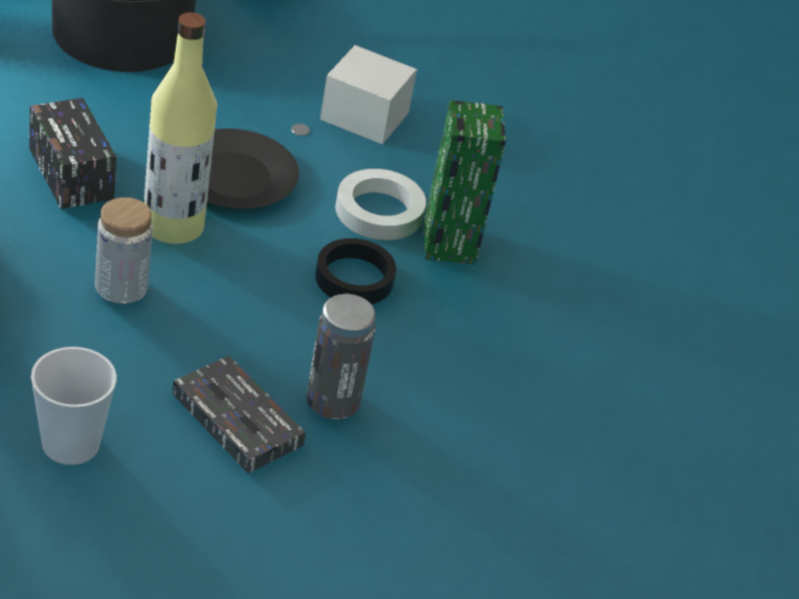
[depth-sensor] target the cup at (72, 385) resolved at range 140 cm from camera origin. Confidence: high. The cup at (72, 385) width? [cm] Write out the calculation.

Distance = 140.0 cm (your figure)
Edge pixels: (36, 405), (109, 405)
Apparent size = 109 − 36 = 73 px
Focal length ≈ 1810 px
True size = distance × apparent size / focal length = 140.0 × 73 / 1810 = 5.6 cm
